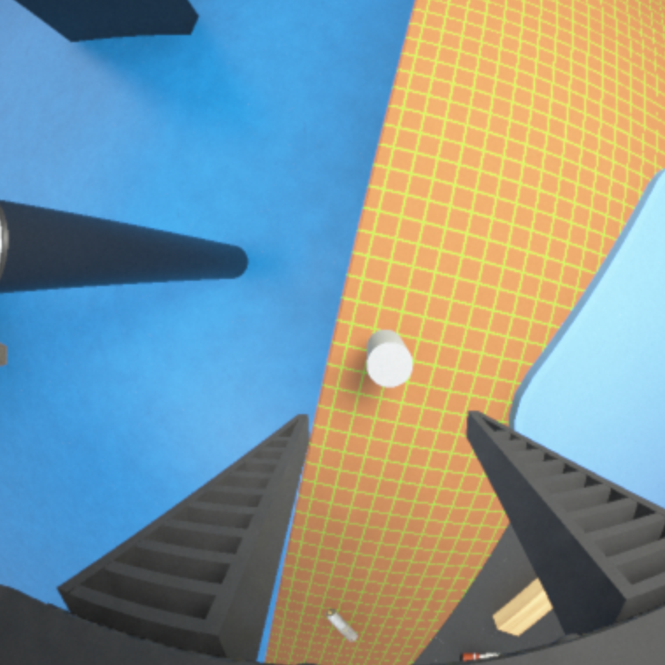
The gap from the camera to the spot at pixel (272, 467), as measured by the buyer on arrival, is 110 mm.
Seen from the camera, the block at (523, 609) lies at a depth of 279 mm.
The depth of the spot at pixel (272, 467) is 110 mm.
